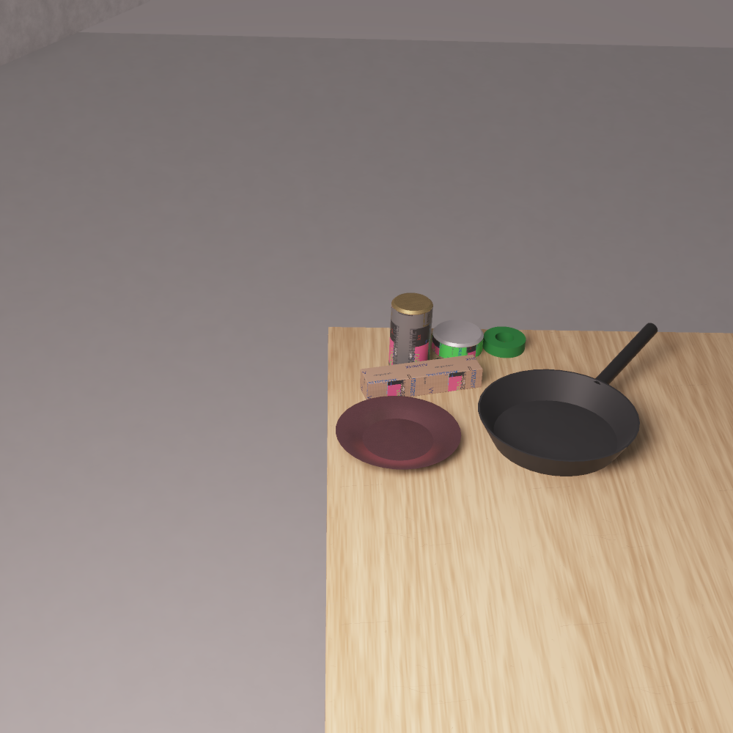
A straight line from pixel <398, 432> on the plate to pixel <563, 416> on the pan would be 0.3 meters long.
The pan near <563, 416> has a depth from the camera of 1.9 meters.
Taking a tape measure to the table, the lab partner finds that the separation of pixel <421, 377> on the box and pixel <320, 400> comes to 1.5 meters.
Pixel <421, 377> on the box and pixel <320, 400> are 1.5 meters apart.
